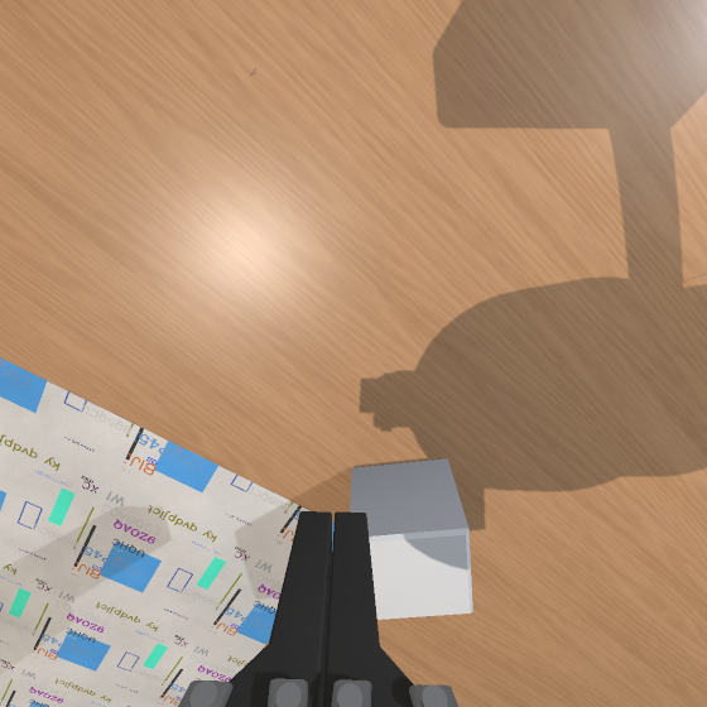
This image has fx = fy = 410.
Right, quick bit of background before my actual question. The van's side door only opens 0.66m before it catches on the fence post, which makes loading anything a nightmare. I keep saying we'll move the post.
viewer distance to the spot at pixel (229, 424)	0.186m.
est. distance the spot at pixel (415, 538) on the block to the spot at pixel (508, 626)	0.134m.
